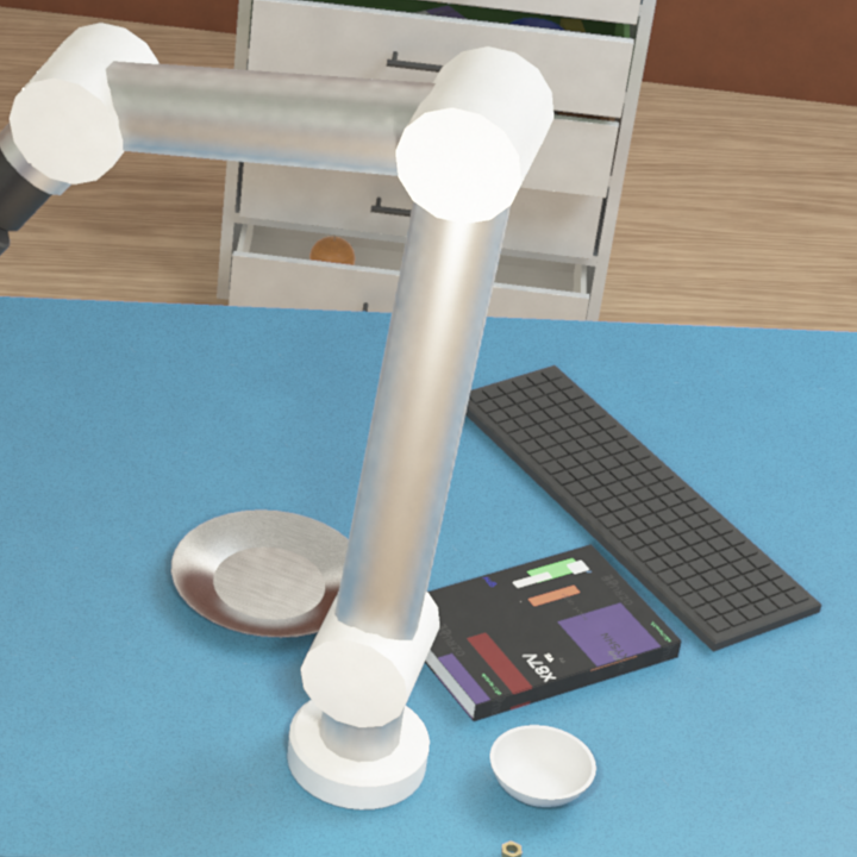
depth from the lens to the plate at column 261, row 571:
2.52 m
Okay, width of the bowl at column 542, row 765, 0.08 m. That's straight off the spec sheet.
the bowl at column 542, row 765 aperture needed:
0.08 m
